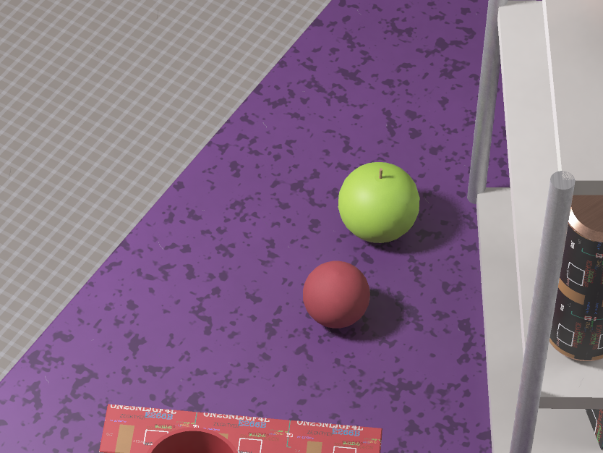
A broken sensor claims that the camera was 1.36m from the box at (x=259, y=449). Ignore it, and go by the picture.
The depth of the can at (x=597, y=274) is 1.51m.
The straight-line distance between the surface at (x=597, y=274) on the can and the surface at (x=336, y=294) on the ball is 0.38m.
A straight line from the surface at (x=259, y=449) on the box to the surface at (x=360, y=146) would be 0.35m long.
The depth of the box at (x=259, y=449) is 1.77m.
